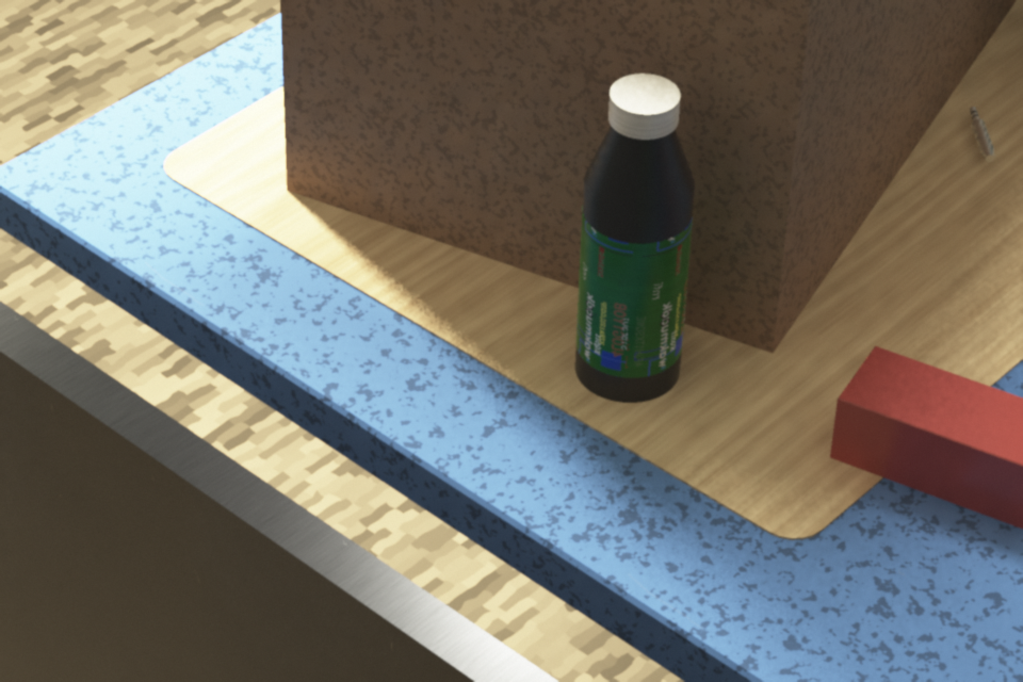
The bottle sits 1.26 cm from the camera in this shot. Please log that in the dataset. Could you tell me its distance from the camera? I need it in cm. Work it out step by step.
1.26 cm can't be right, so I'll go by the picture.
Actual span ≈ 4.7 cm
Opposite edges: (581, 234), (690, 241)
Span in the image = sqrt((690 - 581)^2 + (241 - 234)^2) = 109 px
Focal length ≈ 2880 px
Distance from the camera = focal length * actual span / span in the image = 2880 * 4.7 / 109 = 124.2 cm
